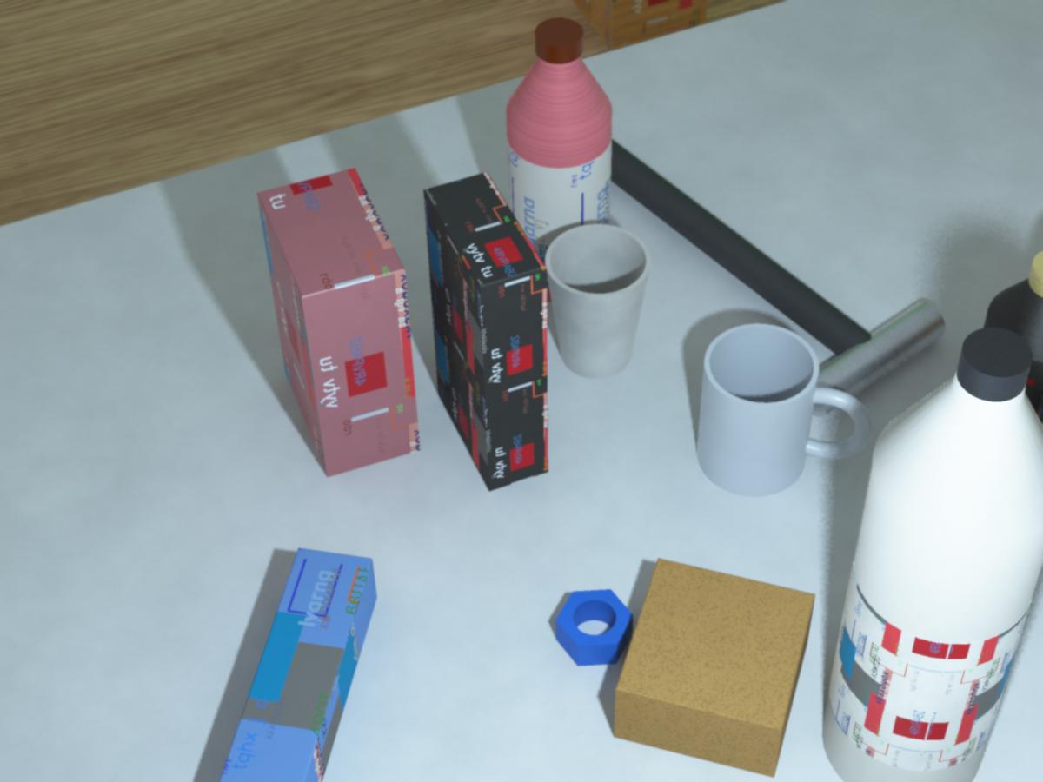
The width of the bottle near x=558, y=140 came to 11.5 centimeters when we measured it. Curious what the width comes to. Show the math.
Physical size = 11.5 cm (from the question)
So the width is 11.5 cm.
